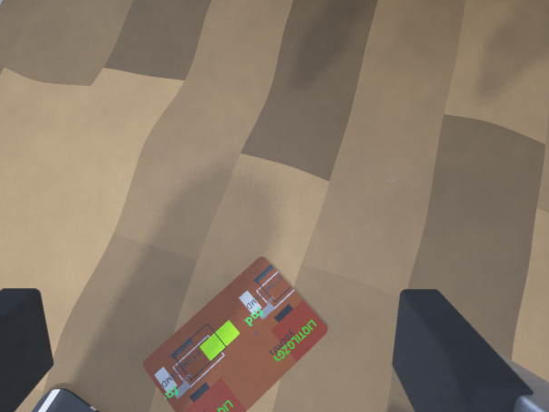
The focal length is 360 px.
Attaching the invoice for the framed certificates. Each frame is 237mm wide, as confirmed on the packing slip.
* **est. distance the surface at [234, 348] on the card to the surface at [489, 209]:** 162mm
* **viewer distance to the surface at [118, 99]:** 233mm
